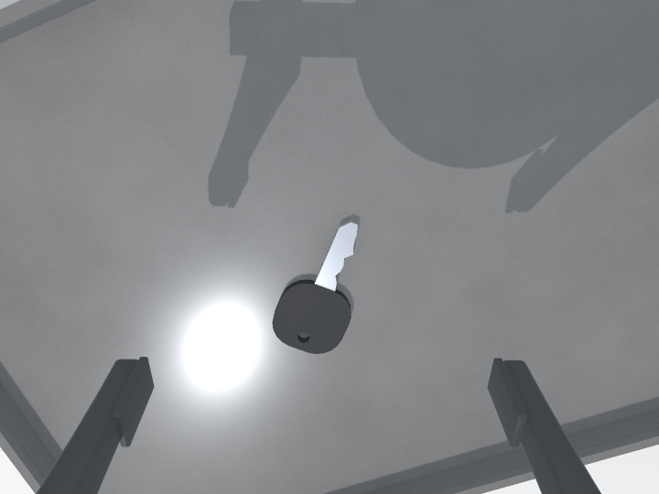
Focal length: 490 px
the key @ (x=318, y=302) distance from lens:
0.16 metres.
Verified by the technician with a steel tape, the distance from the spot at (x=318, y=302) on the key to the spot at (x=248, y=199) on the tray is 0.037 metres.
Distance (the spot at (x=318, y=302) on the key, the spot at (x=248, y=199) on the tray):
0.037 metres.
